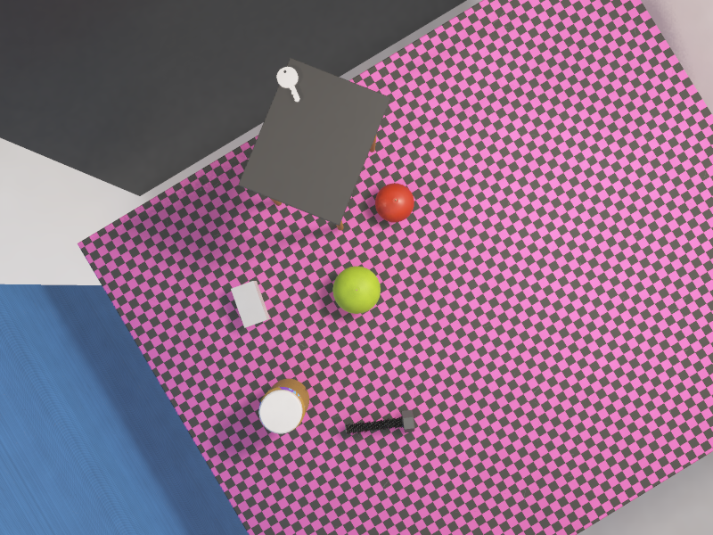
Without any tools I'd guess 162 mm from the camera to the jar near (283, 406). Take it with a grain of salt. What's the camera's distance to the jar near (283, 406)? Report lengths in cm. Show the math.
True span ≈ 6.7 cm
Edges: (269, 390), (300, 422)
Apparent span = √((300 − 269)² + (422 − 390)²) = 45 px
Focal length ≈ 670 px
Depth = focal length × true span / apparent span = 670 × 6.7 / 45 = 99.8 cm
